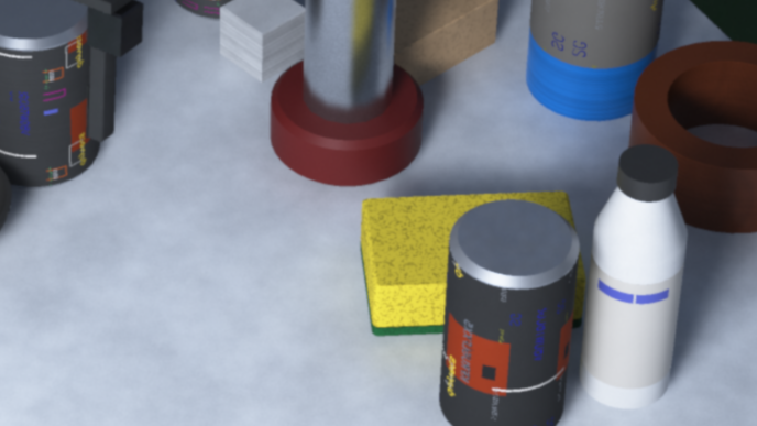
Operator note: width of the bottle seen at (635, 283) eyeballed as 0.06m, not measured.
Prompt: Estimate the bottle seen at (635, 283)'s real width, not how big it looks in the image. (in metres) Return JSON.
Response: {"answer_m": 0.05}

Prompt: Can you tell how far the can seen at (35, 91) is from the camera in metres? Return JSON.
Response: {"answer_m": 1.83}

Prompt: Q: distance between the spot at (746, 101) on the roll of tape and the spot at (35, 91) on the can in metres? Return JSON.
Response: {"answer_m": 0.42}

